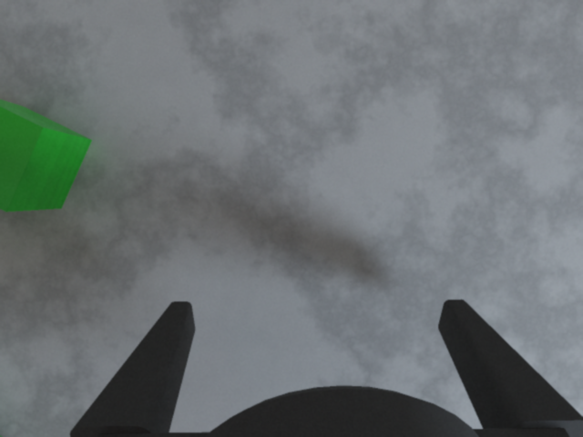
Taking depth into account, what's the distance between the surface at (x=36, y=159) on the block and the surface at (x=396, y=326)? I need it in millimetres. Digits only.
146
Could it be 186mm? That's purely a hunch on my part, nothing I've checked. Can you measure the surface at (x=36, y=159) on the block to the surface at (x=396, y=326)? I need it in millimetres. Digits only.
146
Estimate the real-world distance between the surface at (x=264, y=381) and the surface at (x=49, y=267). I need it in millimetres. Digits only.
100
